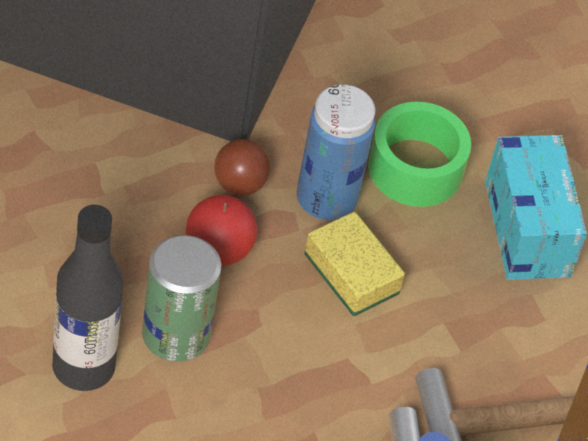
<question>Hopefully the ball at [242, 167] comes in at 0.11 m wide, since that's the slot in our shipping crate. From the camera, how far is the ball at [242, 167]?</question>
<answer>2.27 m from the camera.</answer>
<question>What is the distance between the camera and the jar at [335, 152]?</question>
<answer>It's roughly 2.21 m from the lens.</answer>
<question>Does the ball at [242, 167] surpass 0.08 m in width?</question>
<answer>No</answer>
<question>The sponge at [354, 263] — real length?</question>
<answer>I'd put the sponge at [354, 263] at 0.09 m.</answer>
